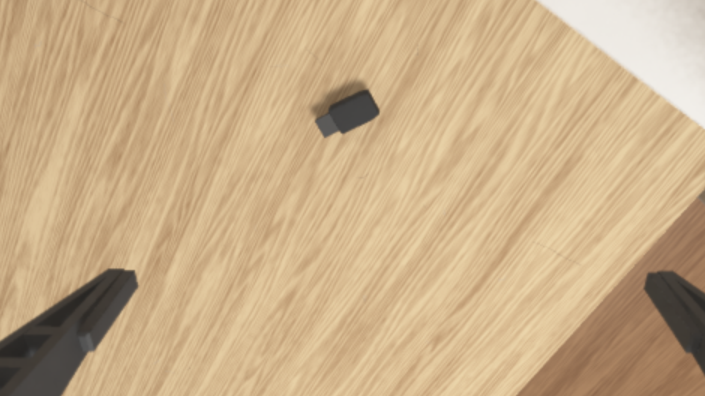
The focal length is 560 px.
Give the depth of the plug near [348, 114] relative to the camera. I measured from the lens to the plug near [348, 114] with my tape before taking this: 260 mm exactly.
According to the information above, 260 mm.
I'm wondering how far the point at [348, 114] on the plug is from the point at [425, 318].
130 mm
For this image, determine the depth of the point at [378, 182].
The depth is 283 mm.
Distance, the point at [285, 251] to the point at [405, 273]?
66 mm
